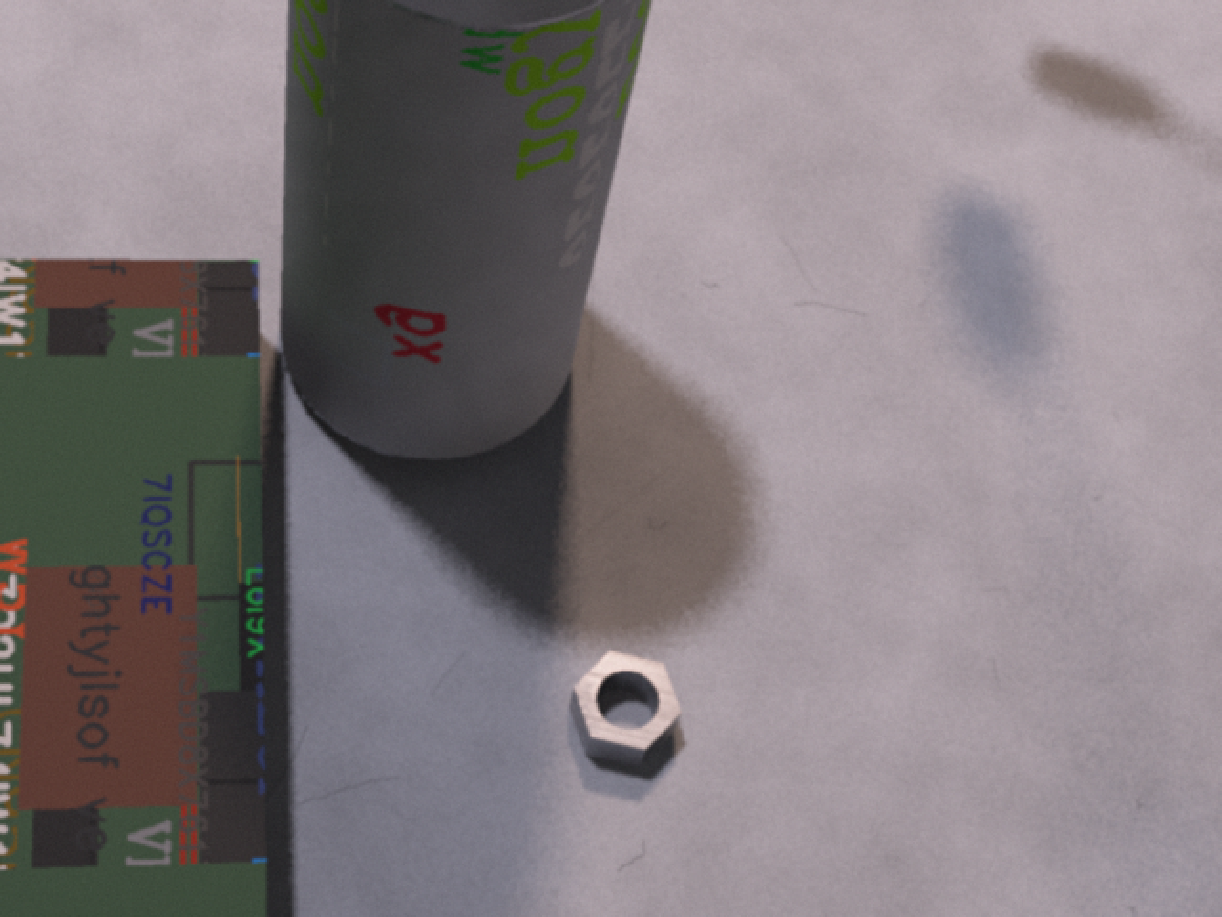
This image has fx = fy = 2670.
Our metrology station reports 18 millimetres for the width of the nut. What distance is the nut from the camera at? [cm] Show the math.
Real size = 1.8 cm, as given
Endpoints: (571, 696), (677, 722)
Size in the image = sqrt((677 - 571)^2 + (722 - 696)^2) = 109 px
Distance from the camera = focal length * real size / size in the image = 2670 * 1.8 / 109 = 44.1 cm
